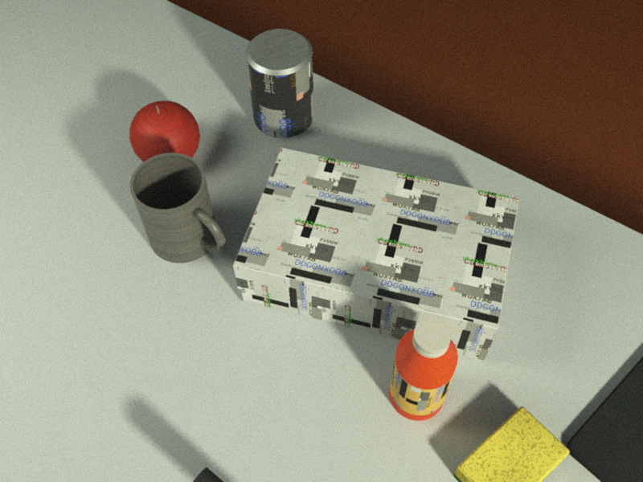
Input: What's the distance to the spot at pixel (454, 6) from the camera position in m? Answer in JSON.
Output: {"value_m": 2.293}
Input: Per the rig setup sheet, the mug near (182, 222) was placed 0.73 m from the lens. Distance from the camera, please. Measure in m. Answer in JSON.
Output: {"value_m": 0.73}
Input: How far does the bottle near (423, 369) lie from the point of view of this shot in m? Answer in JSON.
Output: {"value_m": 0.608}
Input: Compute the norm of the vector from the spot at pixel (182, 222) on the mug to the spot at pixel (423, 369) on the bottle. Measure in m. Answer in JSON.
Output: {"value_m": 0.284}
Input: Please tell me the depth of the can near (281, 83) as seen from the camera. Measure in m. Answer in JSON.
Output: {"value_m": 0.803}
